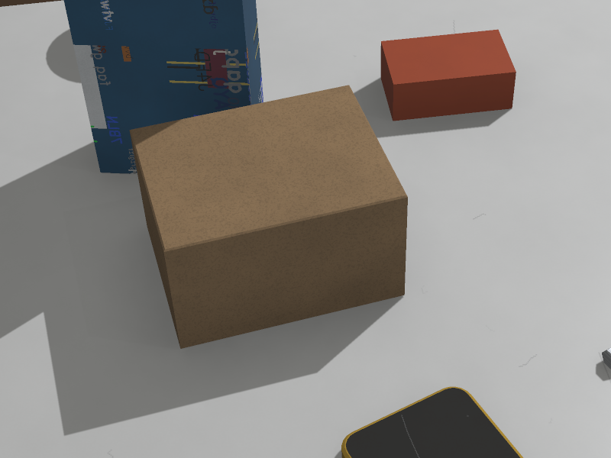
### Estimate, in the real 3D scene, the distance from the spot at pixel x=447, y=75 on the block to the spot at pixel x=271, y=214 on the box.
The straight-line distance between the spot at pixel x=447, y=75 on the block and the spot at pixel x=271, y=214 on the box is 19.2 cm.

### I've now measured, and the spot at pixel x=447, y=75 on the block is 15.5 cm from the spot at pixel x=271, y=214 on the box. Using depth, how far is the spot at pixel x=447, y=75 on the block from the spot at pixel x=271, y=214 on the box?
Between the spot at pixel x=447, y=75 on the block and the spot at pixel x=271, y=214 on the box, the distance is 15.5 cm.

